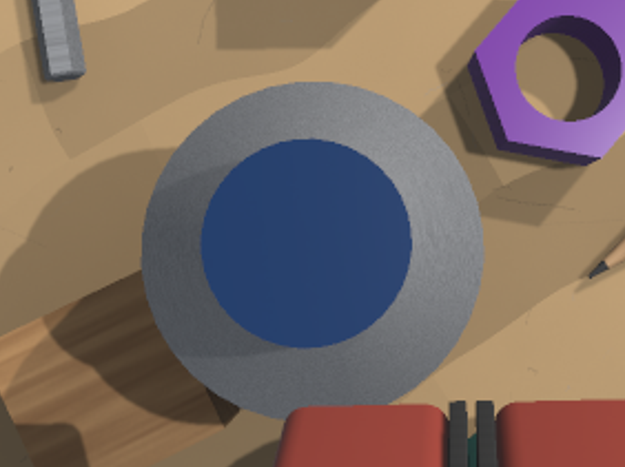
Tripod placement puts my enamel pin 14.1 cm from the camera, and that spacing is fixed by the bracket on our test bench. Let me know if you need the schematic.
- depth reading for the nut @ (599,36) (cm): 28.4
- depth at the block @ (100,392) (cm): 26.1
